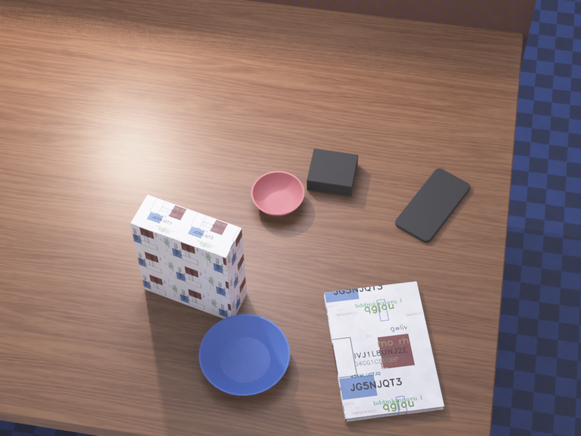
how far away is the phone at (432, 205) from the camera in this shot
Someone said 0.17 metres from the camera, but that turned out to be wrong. 2.08 metres
